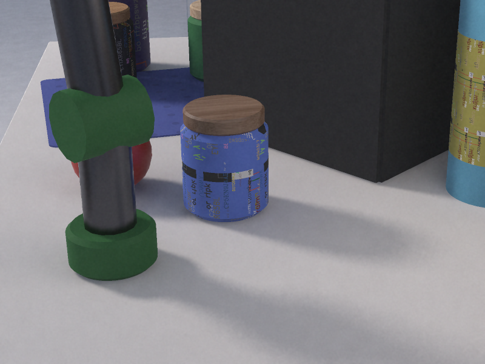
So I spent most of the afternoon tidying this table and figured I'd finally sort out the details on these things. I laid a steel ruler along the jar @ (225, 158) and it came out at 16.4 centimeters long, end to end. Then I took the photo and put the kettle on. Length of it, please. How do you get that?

Physical span = 16.4 cm, as given
No estimate is needed, so the answer is 16.4 cm.
